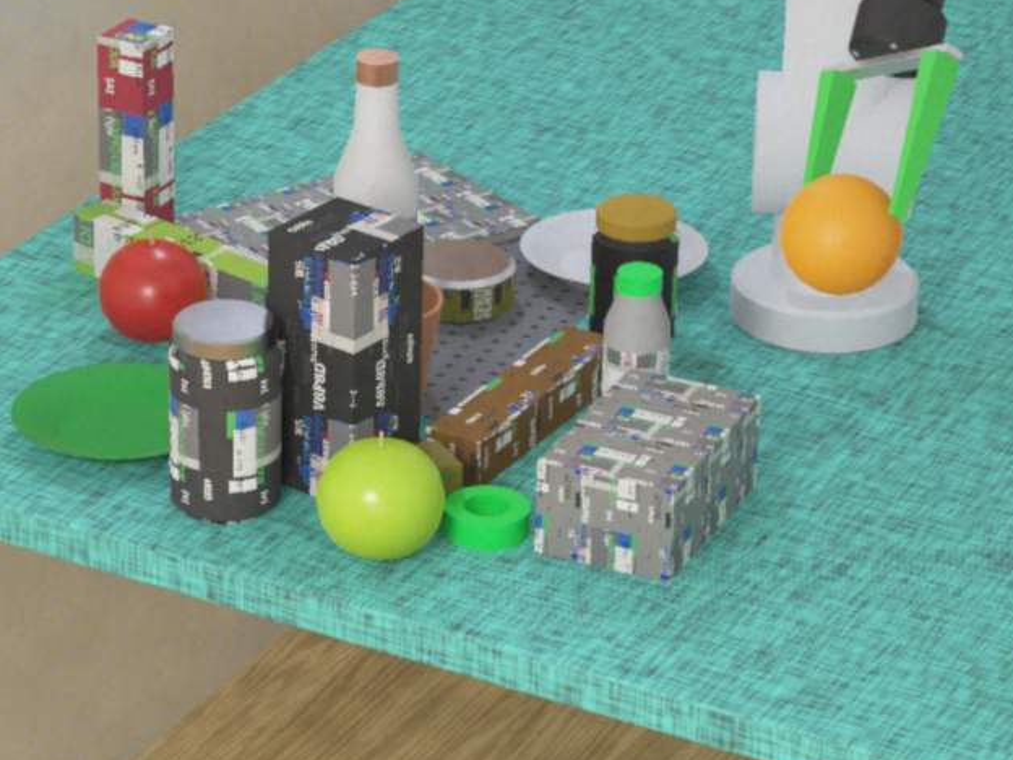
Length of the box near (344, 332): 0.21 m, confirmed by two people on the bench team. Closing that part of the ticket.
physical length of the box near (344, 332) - 0.21 m.
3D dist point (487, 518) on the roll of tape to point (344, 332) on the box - 0.2 m.
